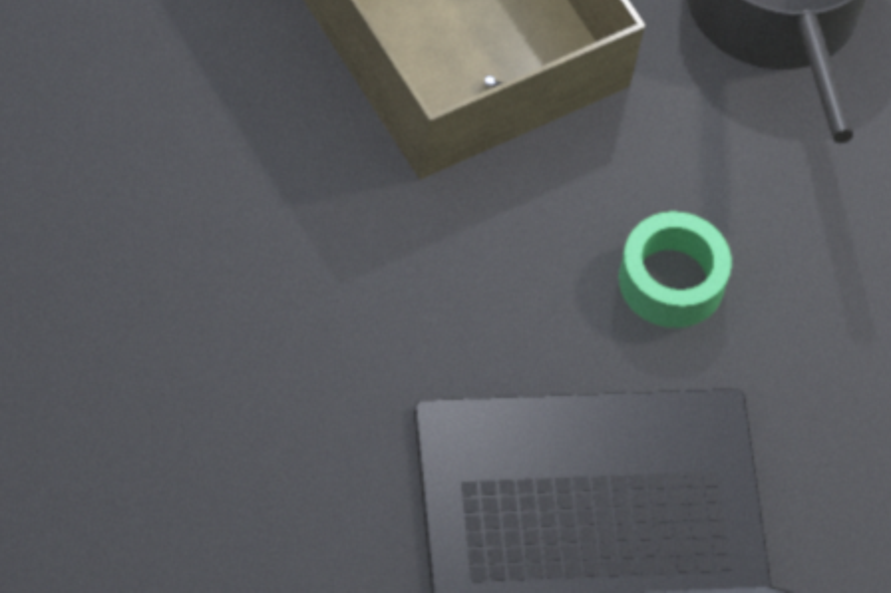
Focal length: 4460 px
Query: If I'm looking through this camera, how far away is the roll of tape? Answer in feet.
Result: 15
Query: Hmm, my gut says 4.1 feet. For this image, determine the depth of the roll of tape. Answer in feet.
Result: 15
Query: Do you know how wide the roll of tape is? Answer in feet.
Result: 0.4
